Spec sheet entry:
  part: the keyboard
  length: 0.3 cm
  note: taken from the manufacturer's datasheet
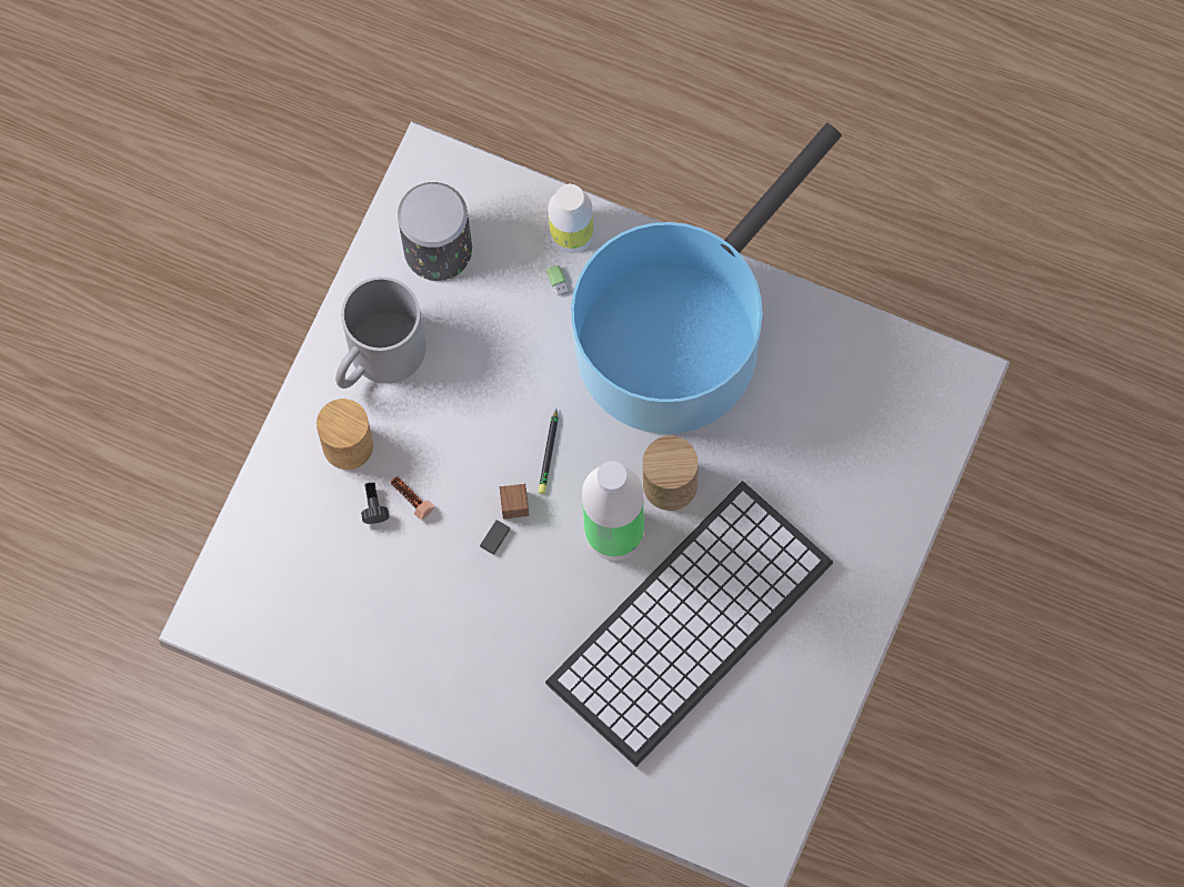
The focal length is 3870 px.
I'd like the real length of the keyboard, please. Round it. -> Roughly 0.3 meters. The 0.3 cm figure must have the wrong number or unit.
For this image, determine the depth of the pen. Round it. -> 4.1 meters
